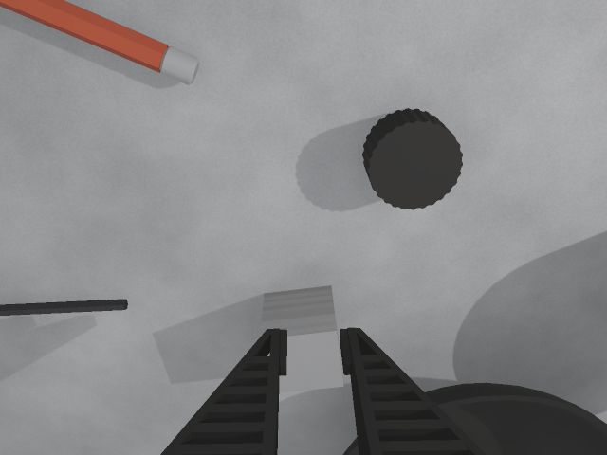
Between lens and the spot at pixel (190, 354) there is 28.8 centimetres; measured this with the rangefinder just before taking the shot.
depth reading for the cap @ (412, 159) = 20.9 centimetres
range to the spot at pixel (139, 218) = 24.4 centimetres
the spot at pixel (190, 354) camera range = 28.8 centimetres
